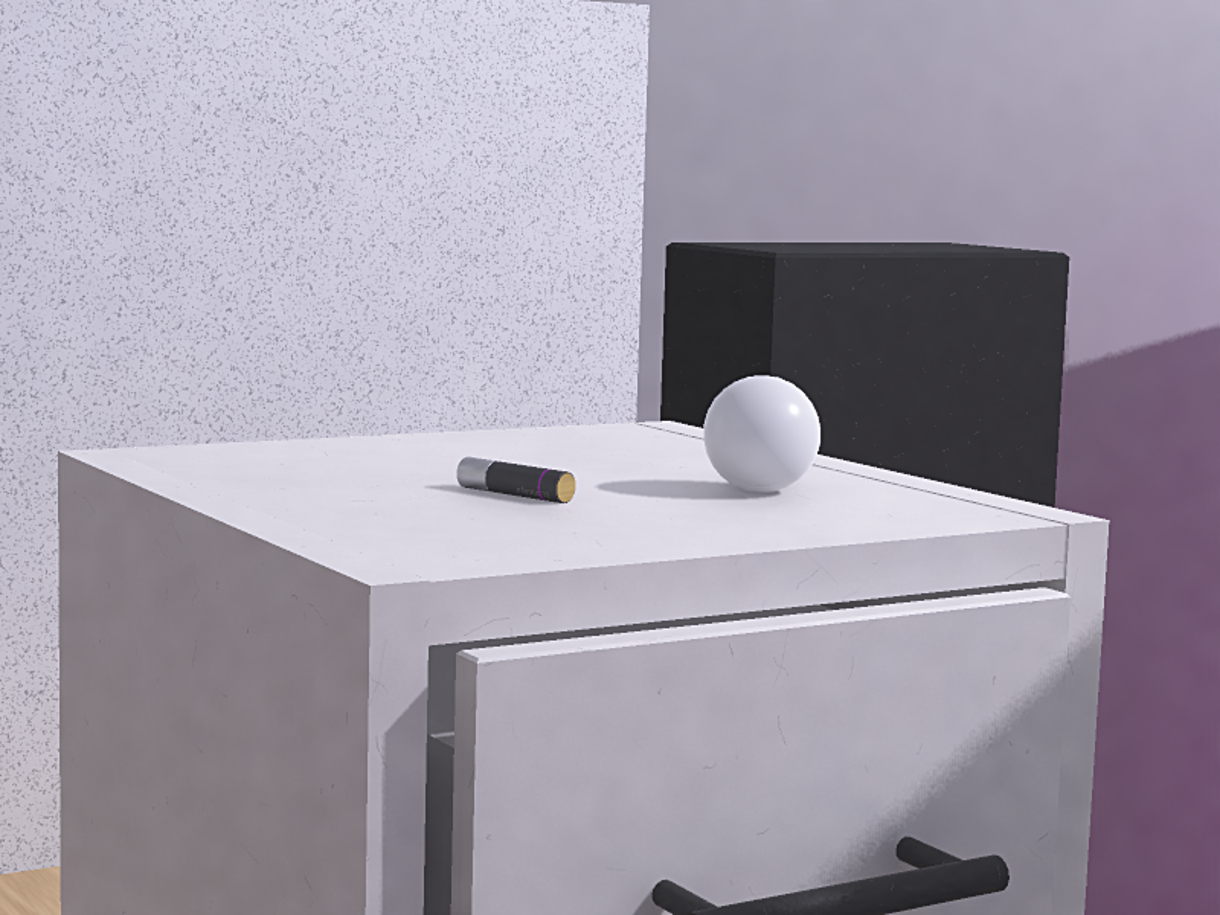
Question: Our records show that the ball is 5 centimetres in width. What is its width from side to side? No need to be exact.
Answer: According to the information above, 5 centimetres.

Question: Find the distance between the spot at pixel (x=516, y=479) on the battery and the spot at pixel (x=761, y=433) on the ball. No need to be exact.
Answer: 11 centimetres

